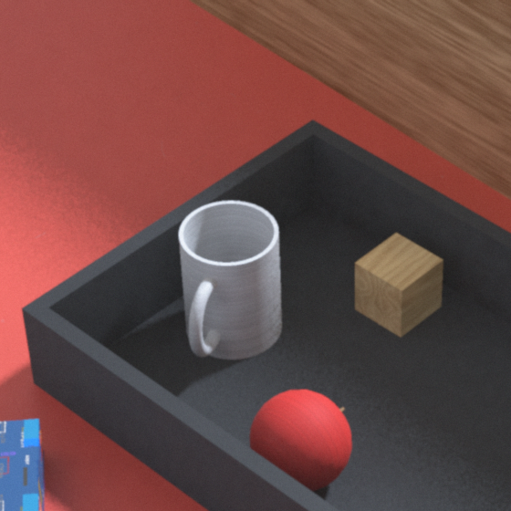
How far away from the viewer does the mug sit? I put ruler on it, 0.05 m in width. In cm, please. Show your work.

Actual size ≈ 5.0 cm, as given
Edges: (182, 281), (279, 278)
Apparent size = √((279 - 182)² + (281 - 278)²) = 97 px
Focal length ≈ 2020 px
Distance = focal length × actual size / apparent size = 2020 × 5.0 / 97 = 104.1 cm
